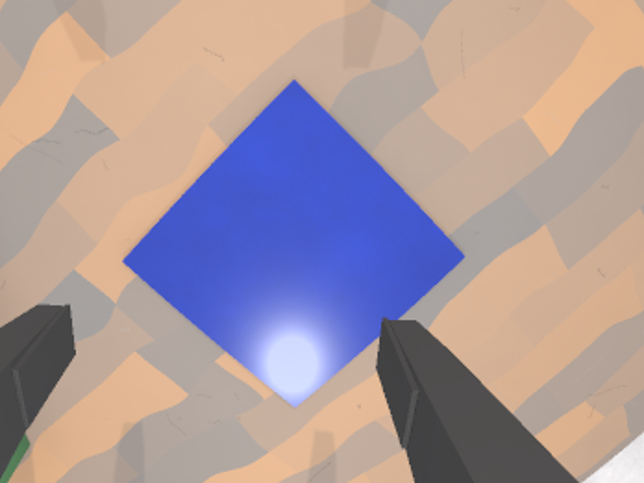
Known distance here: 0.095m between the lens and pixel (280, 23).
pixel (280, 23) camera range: 0.095m
